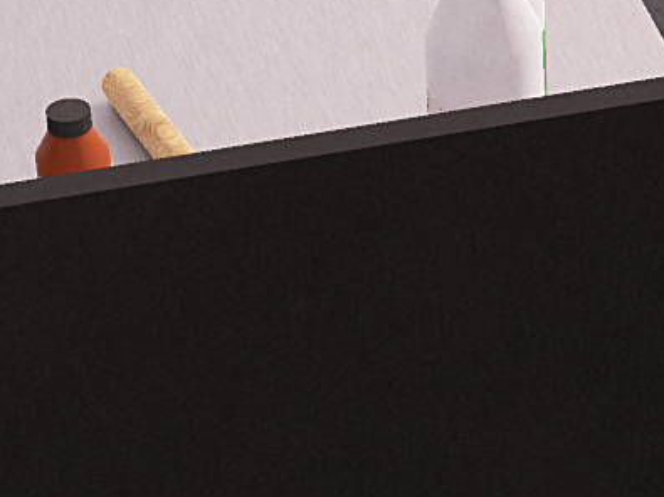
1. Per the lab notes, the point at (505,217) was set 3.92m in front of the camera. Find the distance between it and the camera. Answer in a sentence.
The camera sees the point at (505,217) at a depth of 3.92m.
